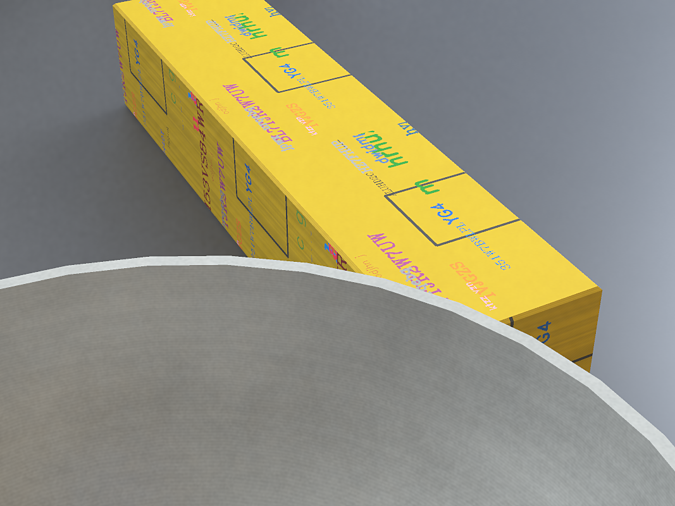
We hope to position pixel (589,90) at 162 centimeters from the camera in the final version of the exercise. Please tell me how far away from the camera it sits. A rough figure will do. The camera depth at pixel (589,90) is 42 centimeters.
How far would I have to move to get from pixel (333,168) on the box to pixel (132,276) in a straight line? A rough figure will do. In the real scene, pixel (333,168) on the box and pixel (132,276) are separated by 9 centimeters, point to point.
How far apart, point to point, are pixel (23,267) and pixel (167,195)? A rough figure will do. Going straight from pixel (23,267) to pixel (167,195) covers 5 centimeters.
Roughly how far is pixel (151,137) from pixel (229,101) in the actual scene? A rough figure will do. Straight-line distance, pixel (151,137) to pixel (229,101): 7 centimeters.
